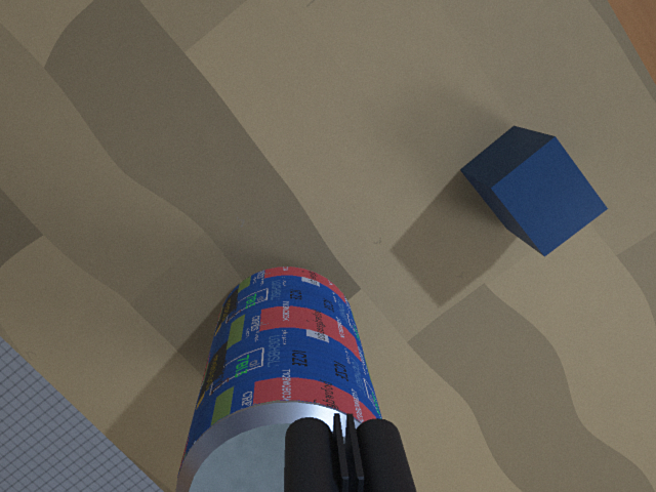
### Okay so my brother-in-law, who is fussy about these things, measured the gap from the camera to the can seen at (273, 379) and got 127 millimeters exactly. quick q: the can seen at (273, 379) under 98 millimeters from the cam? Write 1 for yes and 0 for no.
0

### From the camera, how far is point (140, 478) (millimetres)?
806

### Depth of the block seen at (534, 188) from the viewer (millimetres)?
168

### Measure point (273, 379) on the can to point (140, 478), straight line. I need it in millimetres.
785

